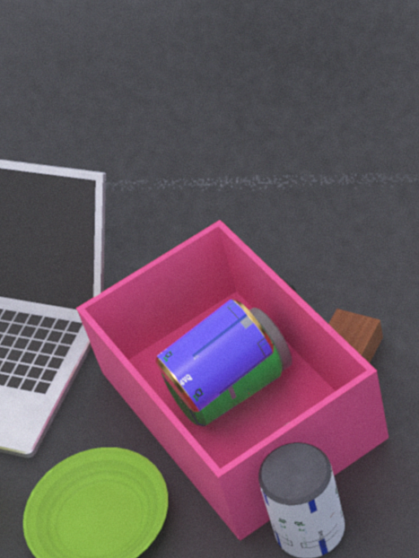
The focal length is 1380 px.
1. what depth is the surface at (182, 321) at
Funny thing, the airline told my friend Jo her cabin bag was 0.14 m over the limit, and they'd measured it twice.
1.68 m
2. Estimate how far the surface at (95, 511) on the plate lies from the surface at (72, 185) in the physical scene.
0.4 m
